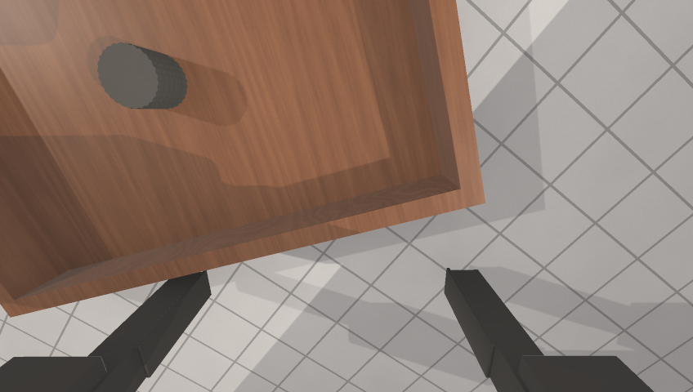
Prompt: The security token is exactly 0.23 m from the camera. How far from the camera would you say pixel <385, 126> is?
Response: approx. 0.088 m

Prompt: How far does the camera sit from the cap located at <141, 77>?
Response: approx. 0.074 m

